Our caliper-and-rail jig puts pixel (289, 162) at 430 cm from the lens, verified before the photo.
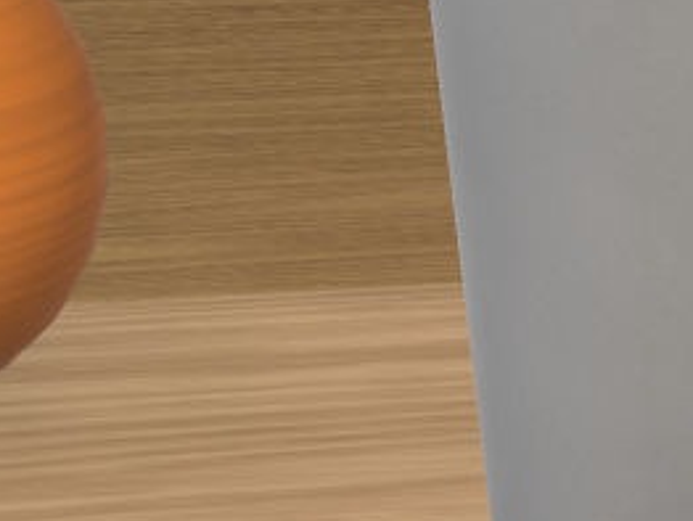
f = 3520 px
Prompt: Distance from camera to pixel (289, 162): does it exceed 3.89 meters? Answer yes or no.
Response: Yes

